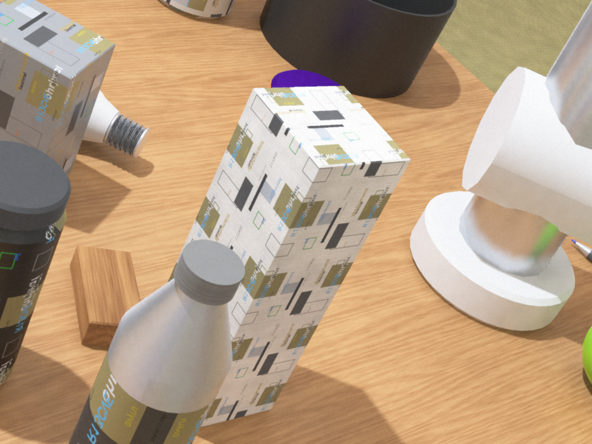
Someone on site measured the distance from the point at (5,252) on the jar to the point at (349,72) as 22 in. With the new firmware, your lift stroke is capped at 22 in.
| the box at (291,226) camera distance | 23 in |
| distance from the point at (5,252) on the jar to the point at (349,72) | 22 in |
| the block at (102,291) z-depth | 28 in |
